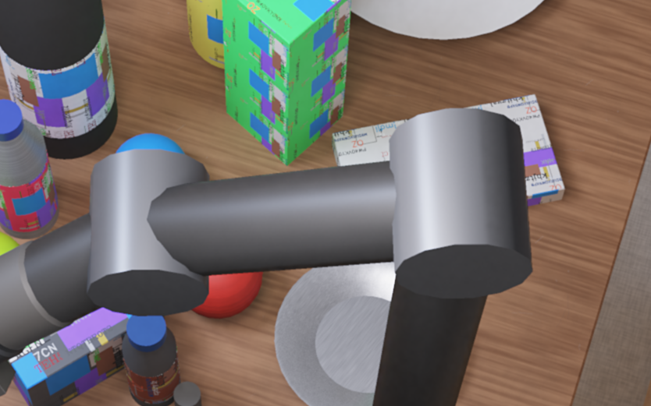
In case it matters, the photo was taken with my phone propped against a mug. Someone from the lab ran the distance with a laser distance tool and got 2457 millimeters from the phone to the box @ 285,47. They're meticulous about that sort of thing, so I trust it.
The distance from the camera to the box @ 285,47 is 2457 millimeters.
